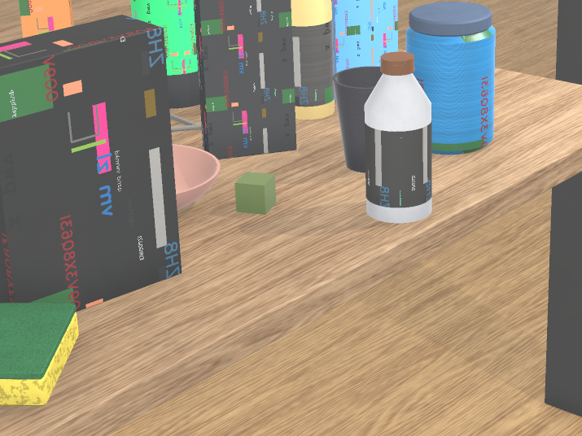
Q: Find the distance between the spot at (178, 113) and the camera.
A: Approx. 1619mm.
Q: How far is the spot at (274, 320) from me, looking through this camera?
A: Approx. 1163mm.
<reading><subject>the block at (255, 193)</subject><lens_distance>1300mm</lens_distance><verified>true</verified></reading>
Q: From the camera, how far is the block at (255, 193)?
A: 1300mm.
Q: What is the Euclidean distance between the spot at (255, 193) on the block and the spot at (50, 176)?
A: Approx. 263mm.
